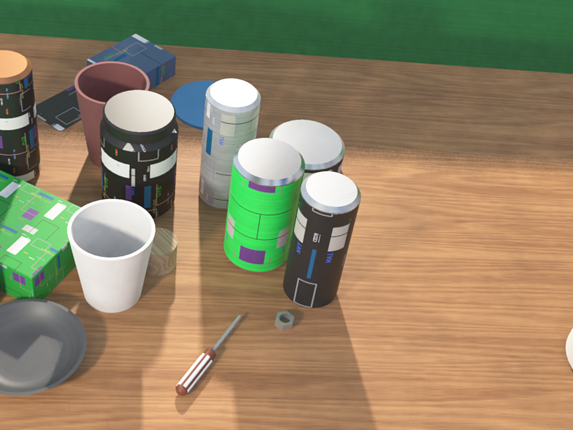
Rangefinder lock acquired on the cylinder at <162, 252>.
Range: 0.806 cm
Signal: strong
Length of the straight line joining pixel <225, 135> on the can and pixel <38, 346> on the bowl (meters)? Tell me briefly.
Roughly 0.26 m in a straight line.
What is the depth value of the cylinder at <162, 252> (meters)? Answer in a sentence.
Roughly 0.806 m. The 0.806 cm figure must have the wrong number or unit.
